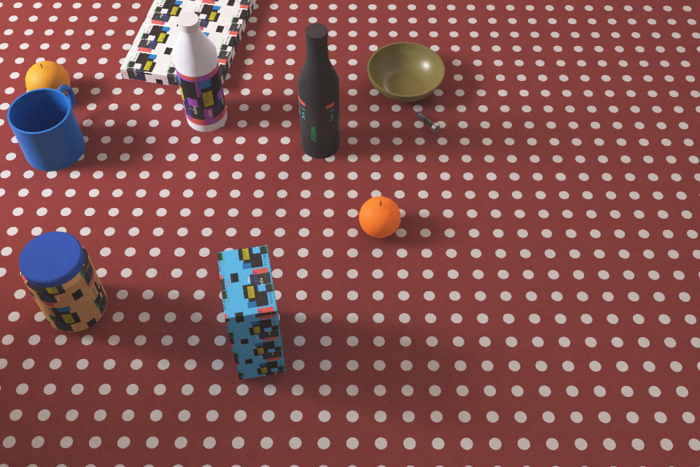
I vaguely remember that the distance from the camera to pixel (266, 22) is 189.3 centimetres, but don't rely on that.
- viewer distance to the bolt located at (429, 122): 132.5 centimetres
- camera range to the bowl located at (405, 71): 140.1 centimetres
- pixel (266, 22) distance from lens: 147.4 centimetres
